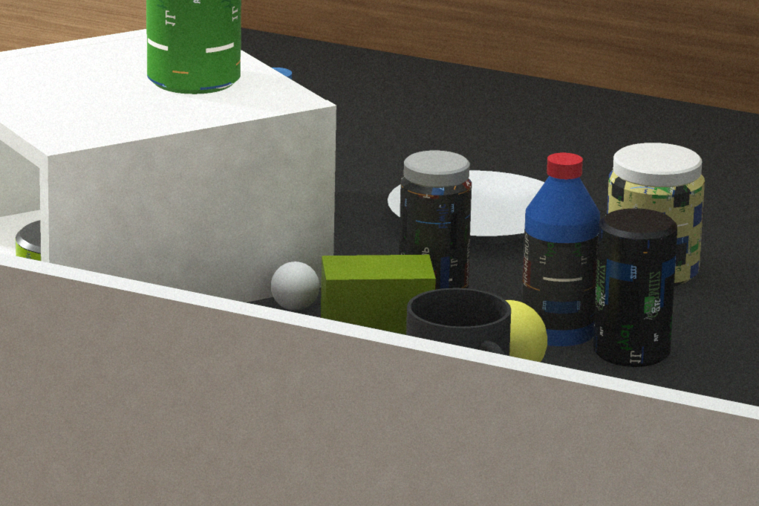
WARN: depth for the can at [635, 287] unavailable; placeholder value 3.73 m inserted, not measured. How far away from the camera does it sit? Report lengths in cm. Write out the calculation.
Physical size ≈ 13.3 cm
Edges: (631, 366), (639, 209)
Size in the image = √((639 − 631)² + (366 − 209)²) = 157 px
Focal length ≈ 3490 px
Depth = focal length × physical size ÷ size in the image = 3490 × 13.3 ÷ 157 = 295.6 cm
